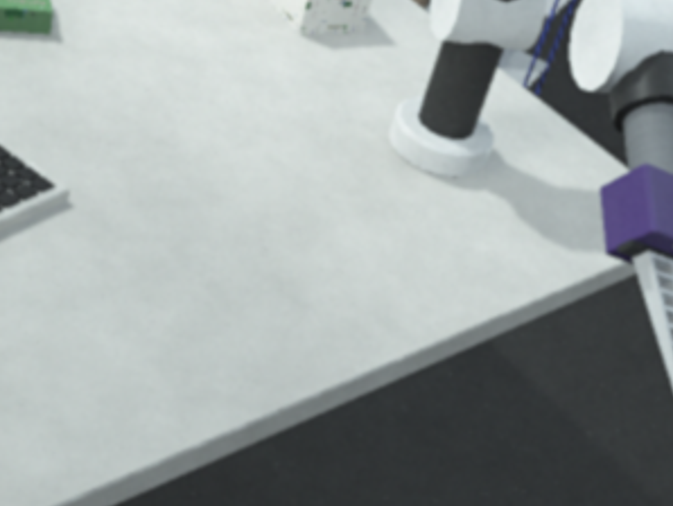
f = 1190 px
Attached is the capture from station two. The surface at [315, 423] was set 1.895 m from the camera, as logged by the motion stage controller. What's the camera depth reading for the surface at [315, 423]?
No need to estimate: it's 1.895 m.

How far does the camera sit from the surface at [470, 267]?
Depth: 1.161 m.

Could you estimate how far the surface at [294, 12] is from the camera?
It's 1.437 m away.

